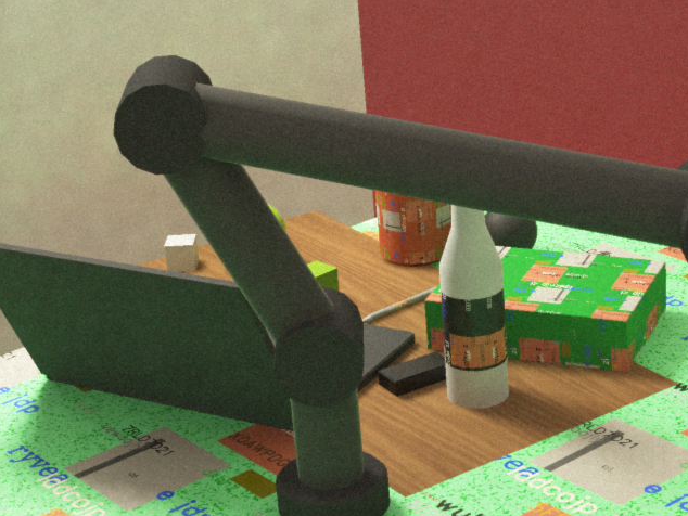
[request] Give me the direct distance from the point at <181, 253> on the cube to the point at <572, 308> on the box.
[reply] Around 1.7 ft.
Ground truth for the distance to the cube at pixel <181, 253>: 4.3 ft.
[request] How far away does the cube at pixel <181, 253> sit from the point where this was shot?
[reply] 4.3 ft.
